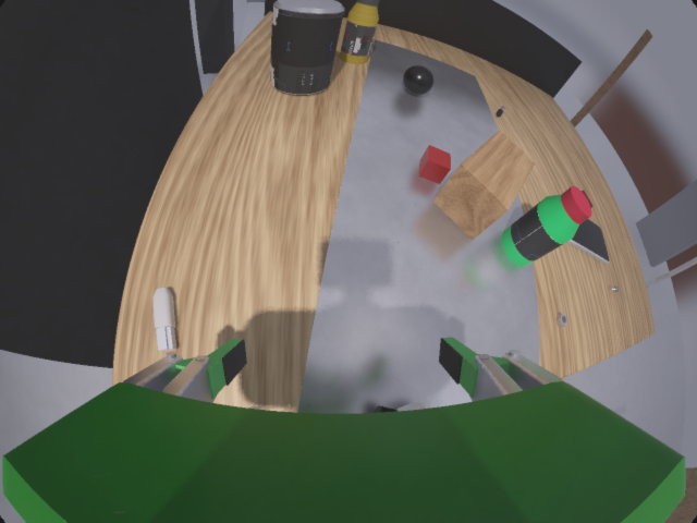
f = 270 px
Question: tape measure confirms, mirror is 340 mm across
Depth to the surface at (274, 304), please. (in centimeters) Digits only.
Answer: 17.5

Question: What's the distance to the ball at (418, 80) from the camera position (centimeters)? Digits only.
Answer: 27.8

